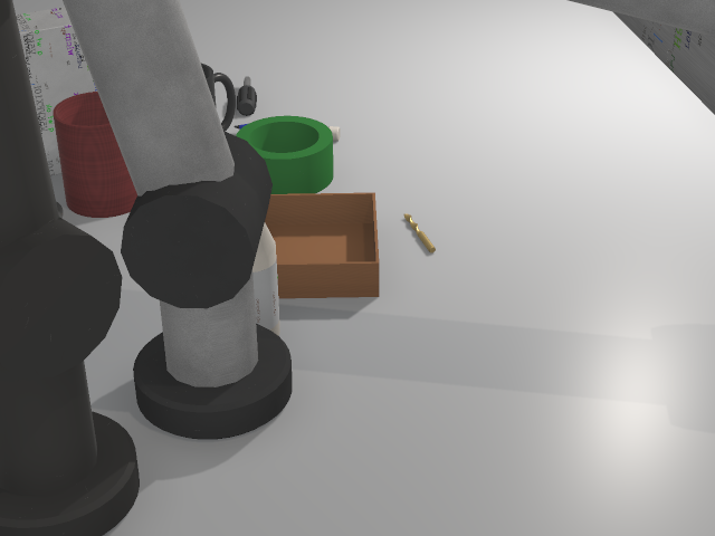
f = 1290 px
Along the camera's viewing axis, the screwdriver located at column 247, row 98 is 1543 millimetres out.
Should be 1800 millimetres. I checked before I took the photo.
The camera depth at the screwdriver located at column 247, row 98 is 1800 millimetres.
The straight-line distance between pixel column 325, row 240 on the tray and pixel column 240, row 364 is 328 millimetres.
